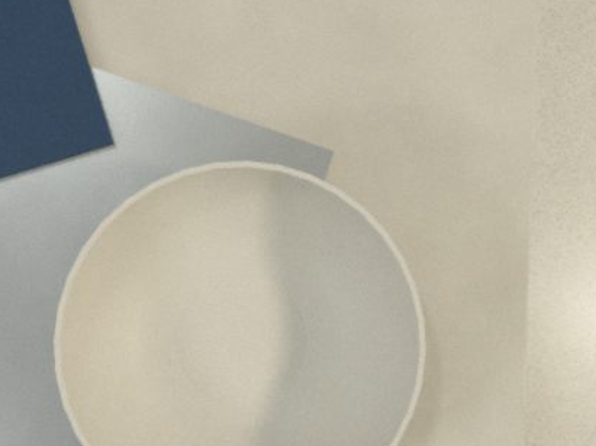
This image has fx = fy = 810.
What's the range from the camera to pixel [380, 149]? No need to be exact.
around 0.48 m

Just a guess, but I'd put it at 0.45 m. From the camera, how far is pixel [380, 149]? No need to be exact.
around 0.48 m

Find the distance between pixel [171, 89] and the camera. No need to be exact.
around 0.47 m

